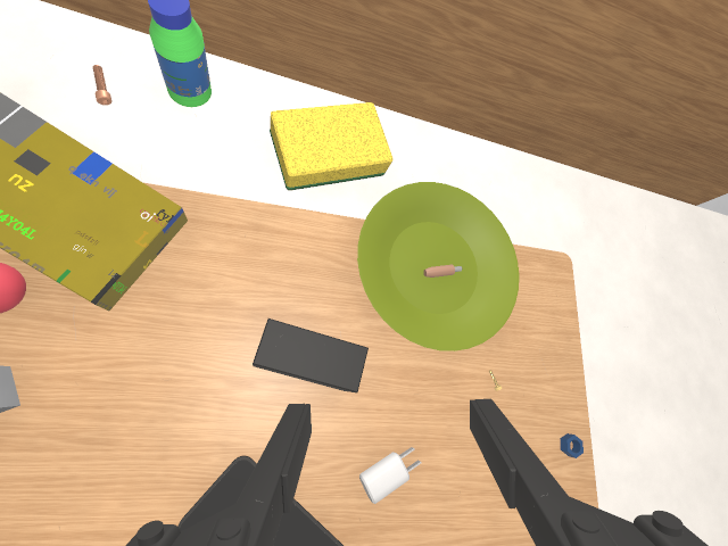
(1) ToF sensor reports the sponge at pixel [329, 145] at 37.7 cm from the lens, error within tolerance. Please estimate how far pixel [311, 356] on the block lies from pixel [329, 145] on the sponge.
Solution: 21 cm
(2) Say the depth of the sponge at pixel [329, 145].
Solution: From what you told me, 37.7 cm.
